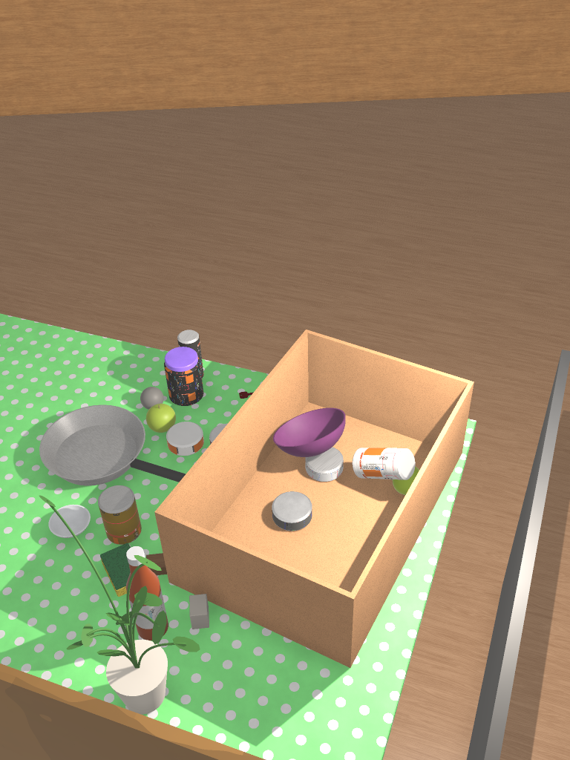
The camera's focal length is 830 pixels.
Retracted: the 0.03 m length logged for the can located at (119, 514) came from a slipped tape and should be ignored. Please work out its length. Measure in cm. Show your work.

Depth ≈ 171.5 cm
Endpoints: (112, 486), (127, 543)
Size in pixels = √((127 − 112)² + (543 − 486)²) = 59 px
Actual size = depth × size in pixels ÷ focal length = 171.5 × 59 ÷ 830 = 12.2 cm
